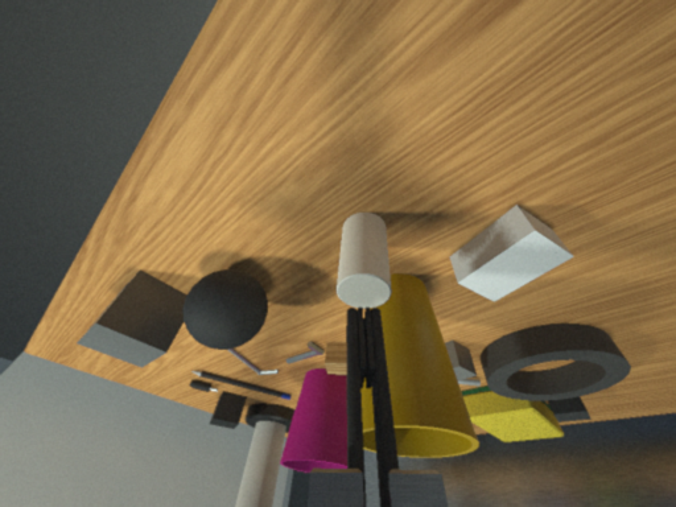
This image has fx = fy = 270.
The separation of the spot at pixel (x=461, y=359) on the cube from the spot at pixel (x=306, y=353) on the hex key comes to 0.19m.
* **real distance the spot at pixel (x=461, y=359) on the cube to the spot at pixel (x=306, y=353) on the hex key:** 0.19m
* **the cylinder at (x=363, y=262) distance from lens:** 0.164m
